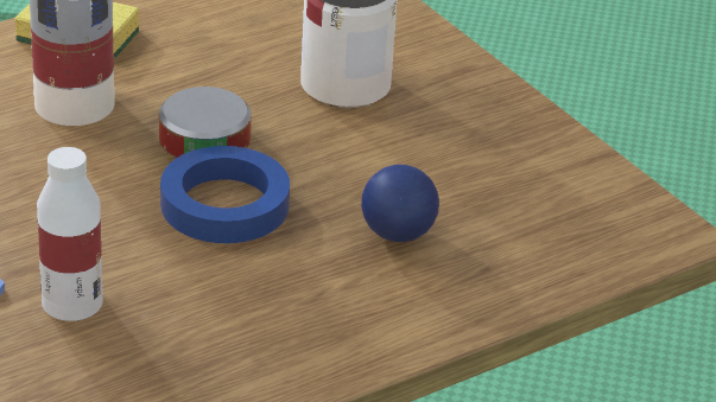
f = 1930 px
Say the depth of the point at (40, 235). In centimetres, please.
152
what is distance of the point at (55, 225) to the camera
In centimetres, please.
150
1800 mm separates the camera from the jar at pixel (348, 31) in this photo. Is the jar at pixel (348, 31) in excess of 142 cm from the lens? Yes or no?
Yes.
